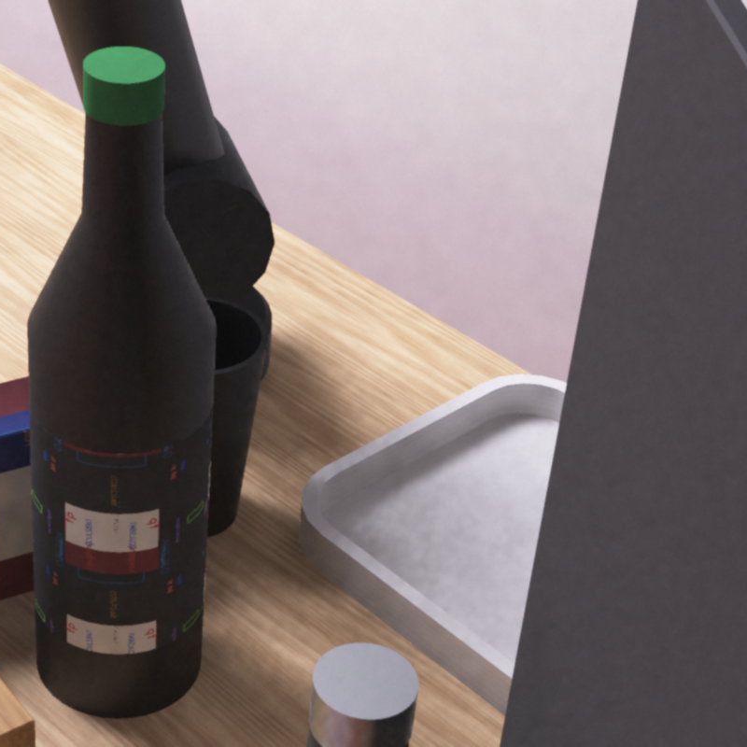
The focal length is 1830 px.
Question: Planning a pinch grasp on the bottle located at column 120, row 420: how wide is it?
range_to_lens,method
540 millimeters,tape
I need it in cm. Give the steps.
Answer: Distance from the camera ~ 54.0 cm, as given
Opposite edges: (29, 382), (213, 382)
Span in pixels = 213 - 29 = 184 px
Actual span = distance from the camera * span in pixels / focal length = 54.0 * 184 / 1830 = 5.4 cm
